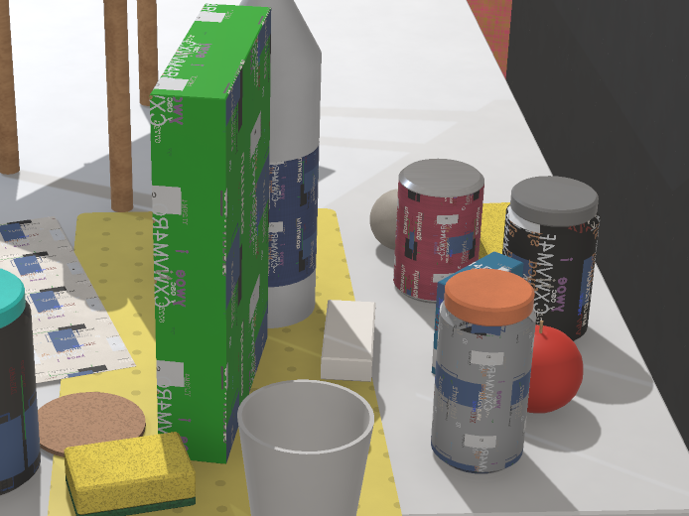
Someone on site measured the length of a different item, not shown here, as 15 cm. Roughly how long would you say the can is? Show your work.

Distance ≈ 144.7 cm
Edge pixels: (435, 303), (442, 159)
Size in pixels = sqrt((442 - 435)^2 + (303 - 159)^2) = 144 px
Focal length ≈ 1650 px
True size = distance * size in pixels / focal length = 144.7 * 144 / 1650 = 12.6 cm
